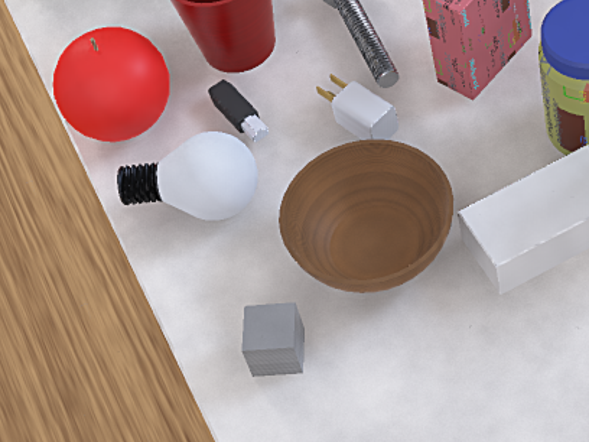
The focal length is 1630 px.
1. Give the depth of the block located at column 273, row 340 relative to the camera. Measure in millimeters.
948mm
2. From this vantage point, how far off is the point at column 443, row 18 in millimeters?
1007mm
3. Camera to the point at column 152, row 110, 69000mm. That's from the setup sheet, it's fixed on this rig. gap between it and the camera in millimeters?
About 1062mm, going by the photo. Is 69000mm a typo?
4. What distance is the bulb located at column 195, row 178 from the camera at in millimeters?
1003mm
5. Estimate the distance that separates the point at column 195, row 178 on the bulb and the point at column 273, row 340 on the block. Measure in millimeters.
120mm
